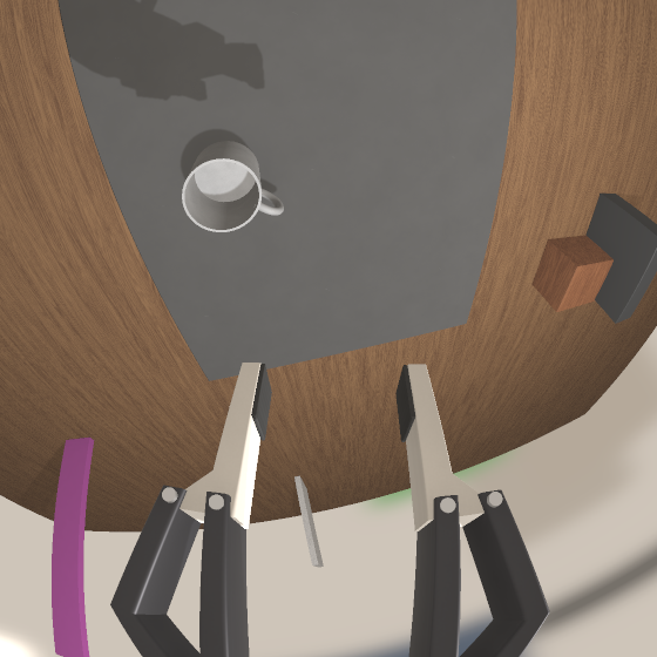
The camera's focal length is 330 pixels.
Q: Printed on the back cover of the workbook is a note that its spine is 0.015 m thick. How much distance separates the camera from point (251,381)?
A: 0.114 m
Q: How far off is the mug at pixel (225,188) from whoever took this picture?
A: 0.396 m
